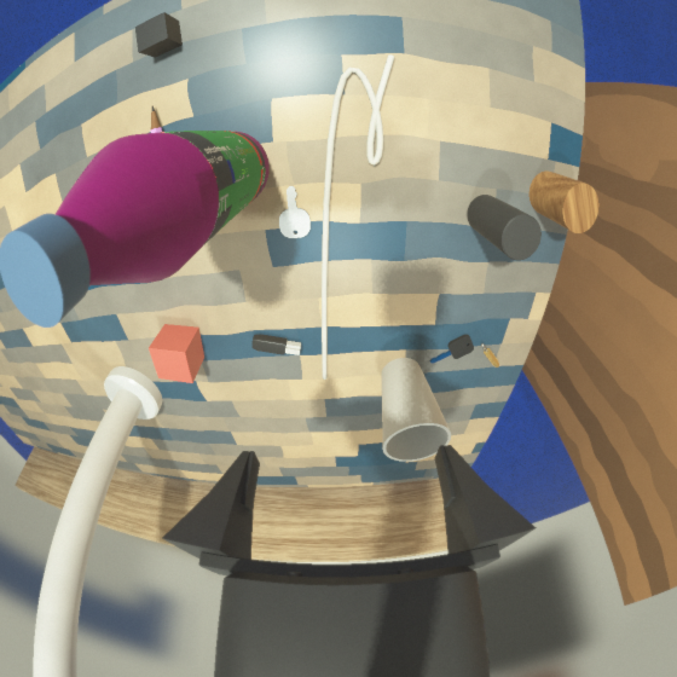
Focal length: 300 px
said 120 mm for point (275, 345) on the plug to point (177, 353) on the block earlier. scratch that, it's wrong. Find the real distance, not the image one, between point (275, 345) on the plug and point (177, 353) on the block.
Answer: Approximately 99 mm.
